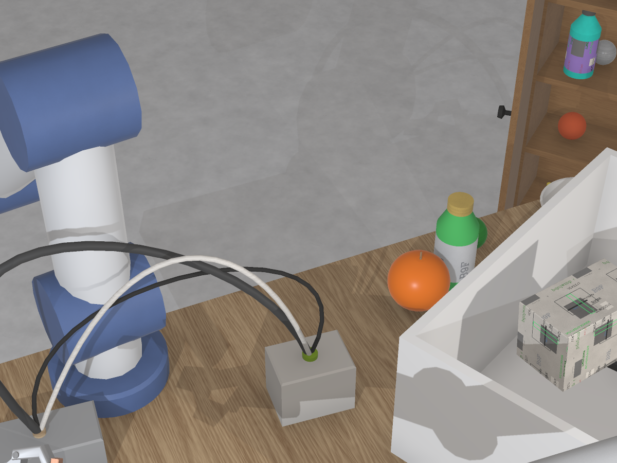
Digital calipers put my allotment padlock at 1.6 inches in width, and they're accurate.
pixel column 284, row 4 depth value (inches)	142.6
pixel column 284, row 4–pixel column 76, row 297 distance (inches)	104.3
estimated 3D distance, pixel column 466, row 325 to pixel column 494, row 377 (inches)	4.7
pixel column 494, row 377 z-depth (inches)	48.2
